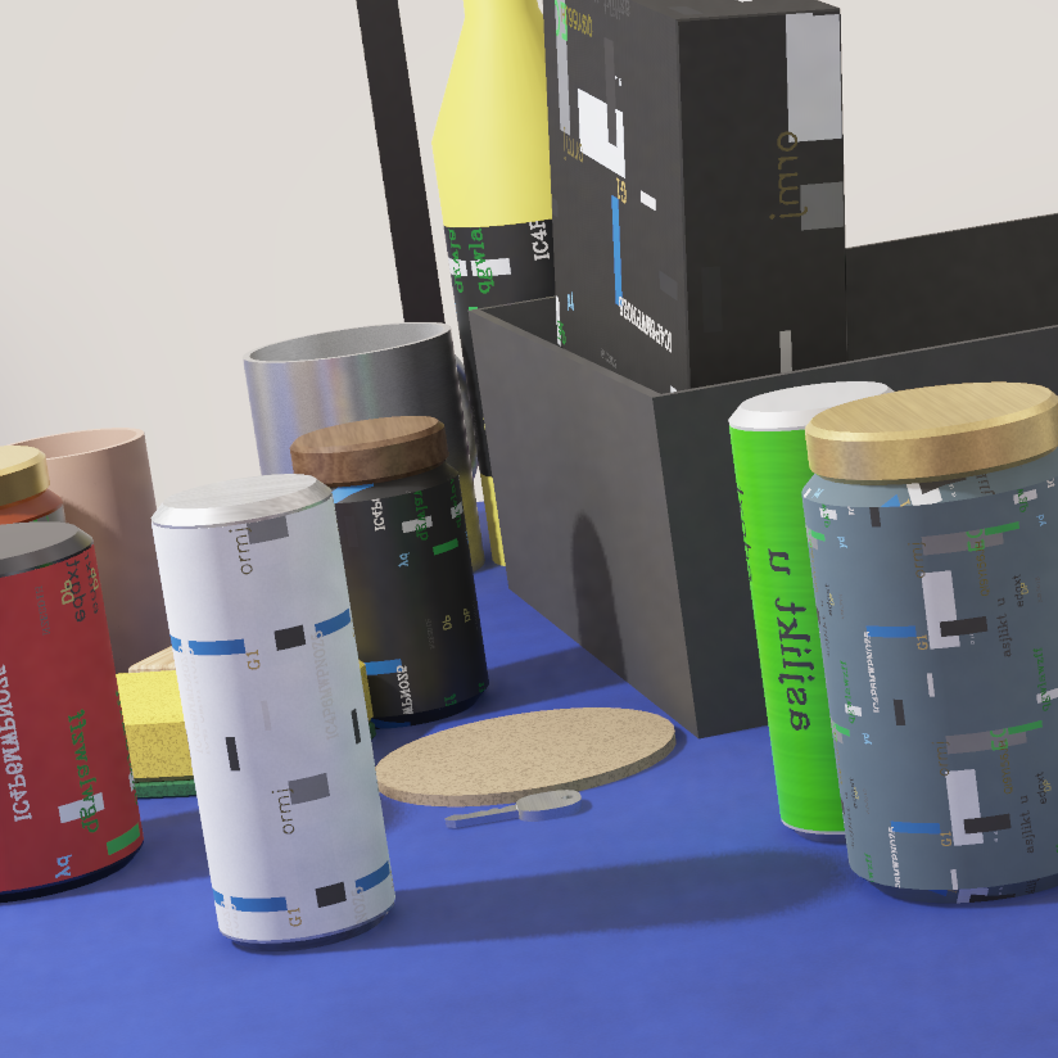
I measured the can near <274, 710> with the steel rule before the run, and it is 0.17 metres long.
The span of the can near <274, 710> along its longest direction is 0.17 metres.
